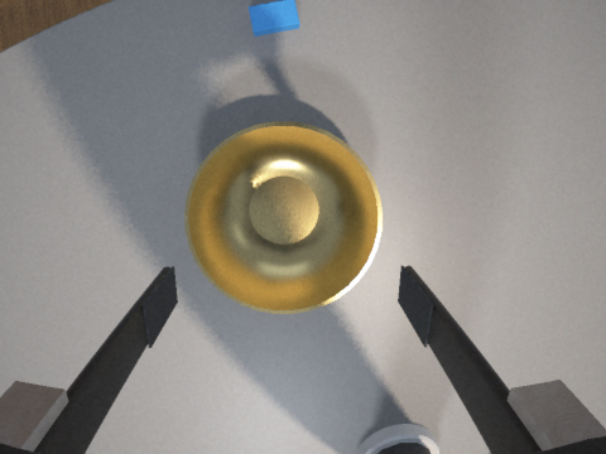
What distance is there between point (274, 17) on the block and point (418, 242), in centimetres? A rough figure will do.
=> Roughly 21 centimetres in a straight line.
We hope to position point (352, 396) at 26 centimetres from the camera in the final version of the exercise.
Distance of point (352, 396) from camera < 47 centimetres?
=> yep
